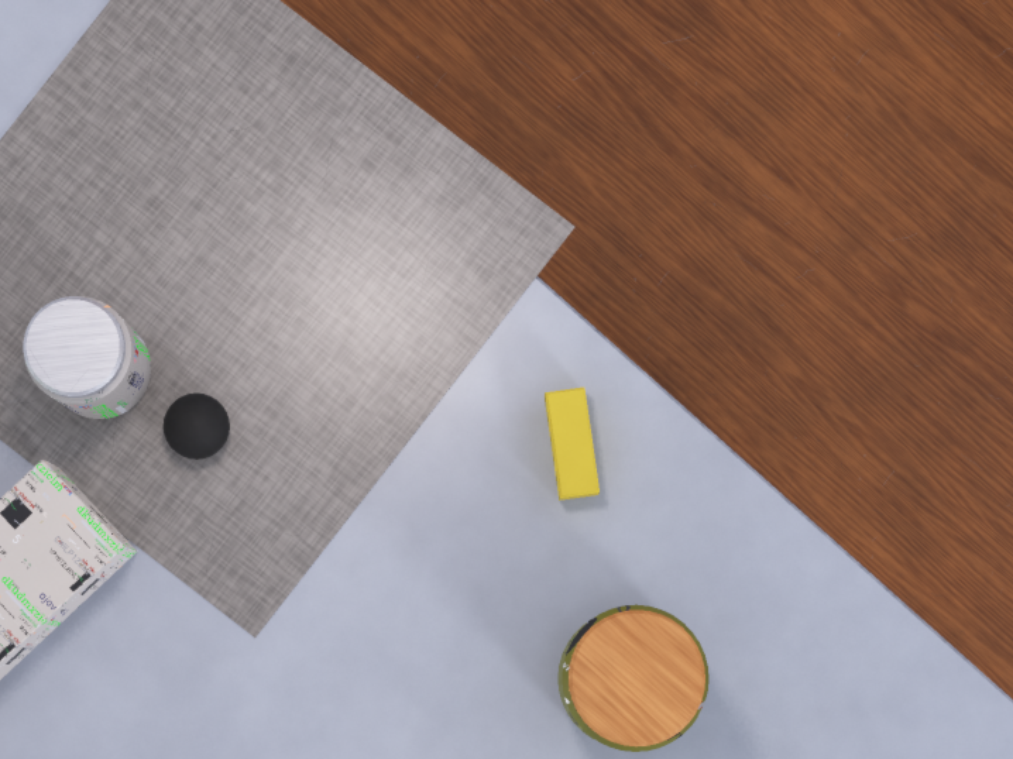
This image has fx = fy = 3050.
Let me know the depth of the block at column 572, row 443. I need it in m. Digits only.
1.82

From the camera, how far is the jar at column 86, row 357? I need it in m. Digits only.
1.72

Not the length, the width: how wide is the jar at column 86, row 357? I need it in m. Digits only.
0.06

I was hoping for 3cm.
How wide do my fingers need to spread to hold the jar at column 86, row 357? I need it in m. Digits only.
0.06

